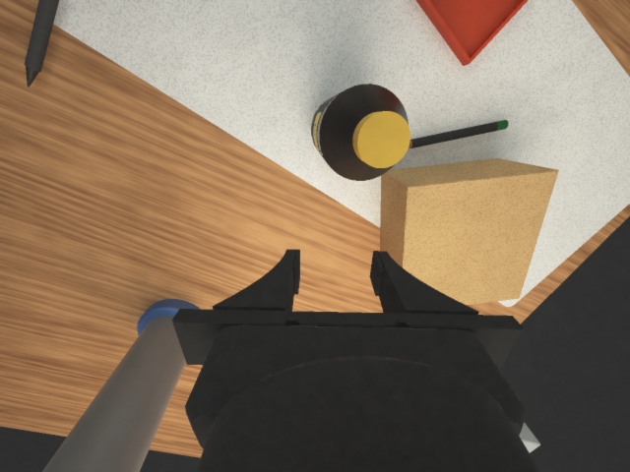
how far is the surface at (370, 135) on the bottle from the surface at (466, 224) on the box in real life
The 3D distance between the surface at (466, 224) on the box and the surface at (370, 135) on the bottle comes to 0.164m.
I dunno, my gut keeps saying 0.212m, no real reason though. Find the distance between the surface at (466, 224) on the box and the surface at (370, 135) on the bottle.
Straight-line distance, the surface at (466, 224) on the box to the surface at (370, 135) on the bottle: 0.164m.
